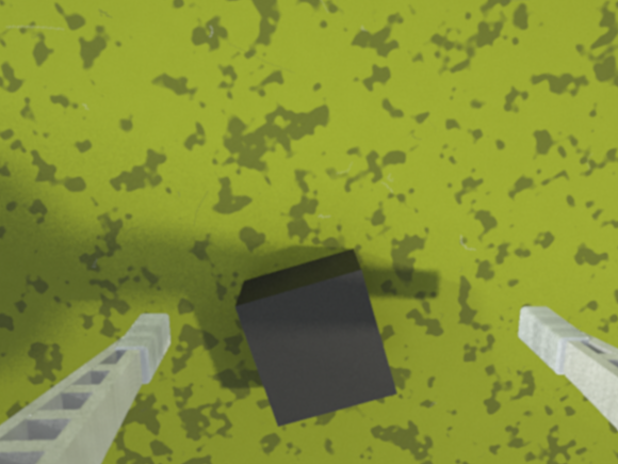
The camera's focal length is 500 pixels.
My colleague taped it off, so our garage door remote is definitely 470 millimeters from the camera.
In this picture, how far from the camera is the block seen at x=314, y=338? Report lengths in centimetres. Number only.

13.6

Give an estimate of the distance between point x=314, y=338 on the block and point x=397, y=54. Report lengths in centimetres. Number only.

8.2

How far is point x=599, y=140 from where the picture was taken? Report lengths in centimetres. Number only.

14.6

